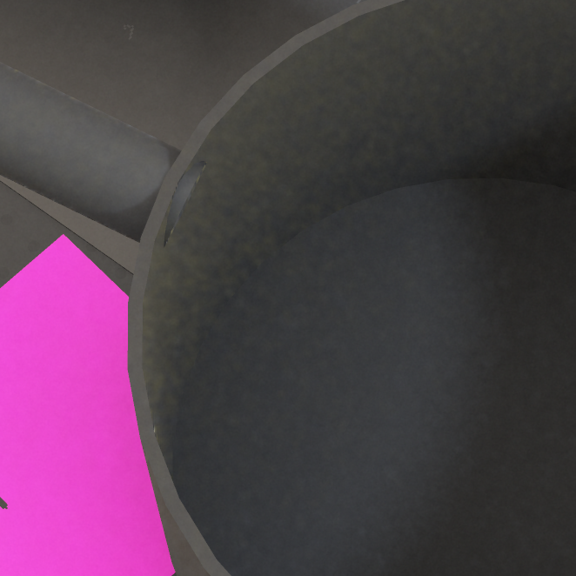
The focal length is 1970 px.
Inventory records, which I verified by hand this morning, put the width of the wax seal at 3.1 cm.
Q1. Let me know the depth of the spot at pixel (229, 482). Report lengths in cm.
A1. about 48.4 cm

